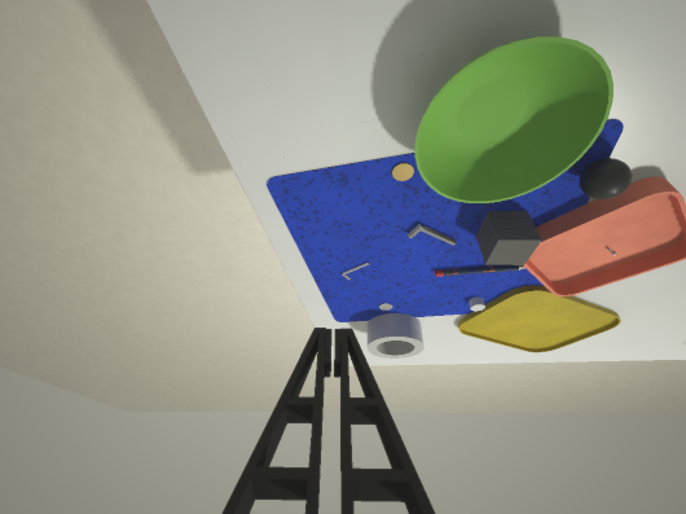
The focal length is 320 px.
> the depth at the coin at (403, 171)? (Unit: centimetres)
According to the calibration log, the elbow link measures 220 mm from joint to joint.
roughly 35.9 cm
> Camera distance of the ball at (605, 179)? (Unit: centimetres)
roughly 32.1 cm
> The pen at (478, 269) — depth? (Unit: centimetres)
roughly 49.7 cm
